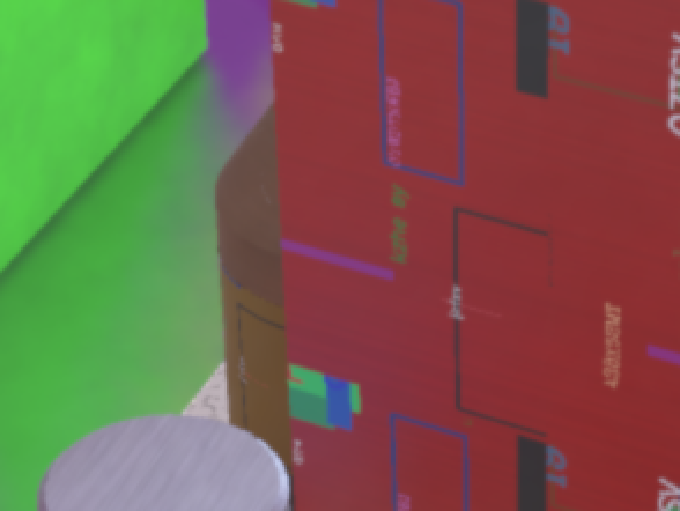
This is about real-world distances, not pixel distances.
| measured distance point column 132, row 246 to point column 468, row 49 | 1571 mm. |
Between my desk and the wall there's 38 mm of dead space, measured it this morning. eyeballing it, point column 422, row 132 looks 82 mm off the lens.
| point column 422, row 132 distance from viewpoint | 644 mm. |
